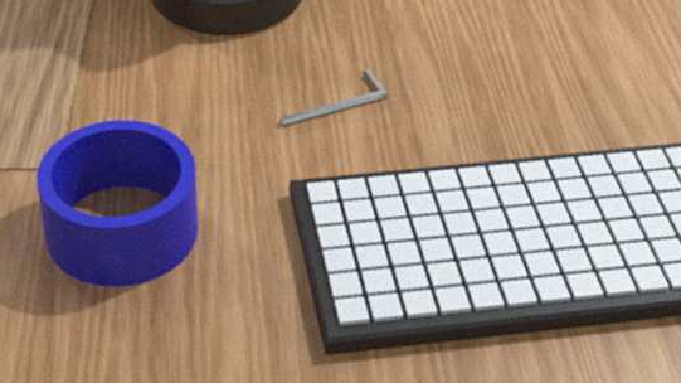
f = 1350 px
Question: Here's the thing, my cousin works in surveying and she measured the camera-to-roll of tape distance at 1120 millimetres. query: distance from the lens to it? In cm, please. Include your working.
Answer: Distance from the camera ≈ 112.0 cm (from the question)
No estimate is needed, so the answer is 112.0 cm.
